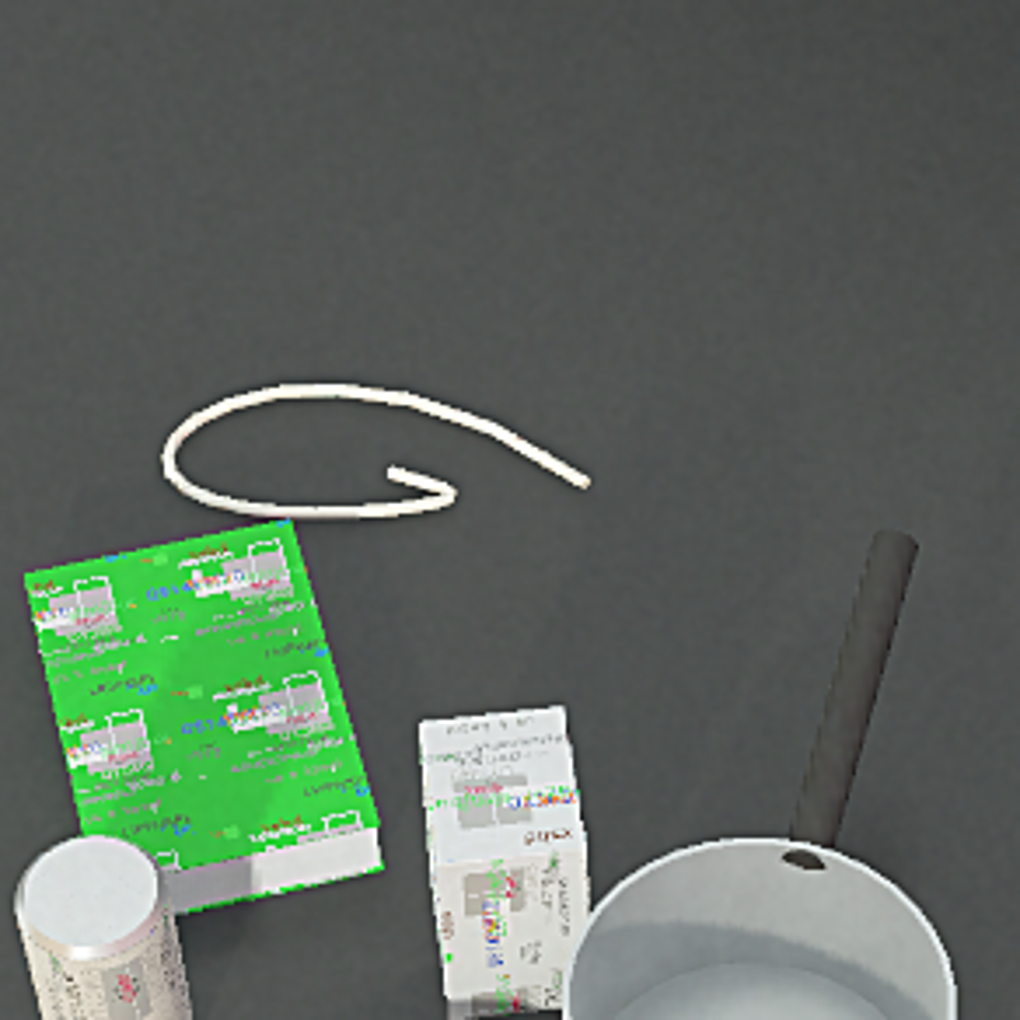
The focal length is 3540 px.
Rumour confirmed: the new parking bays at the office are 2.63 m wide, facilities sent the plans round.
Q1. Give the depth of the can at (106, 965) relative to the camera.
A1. 1.52 m

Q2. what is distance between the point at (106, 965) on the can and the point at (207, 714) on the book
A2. 0.21 m

